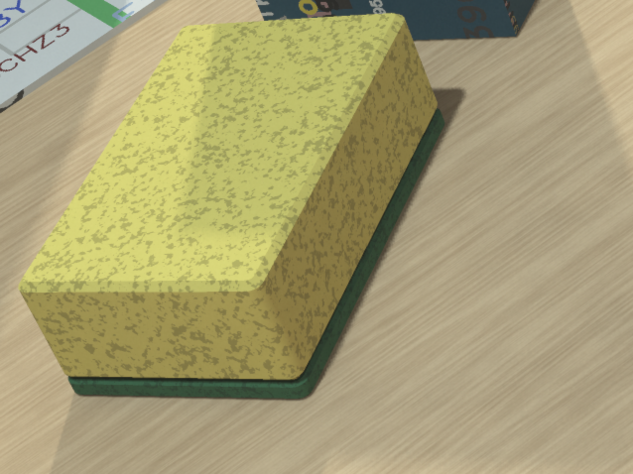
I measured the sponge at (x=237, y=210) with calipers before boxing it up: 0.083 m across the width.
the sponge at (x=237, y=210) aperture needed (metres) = 0.083
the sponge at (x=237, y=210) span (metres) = 0.122
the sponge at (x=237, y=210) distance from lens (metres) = 0.64
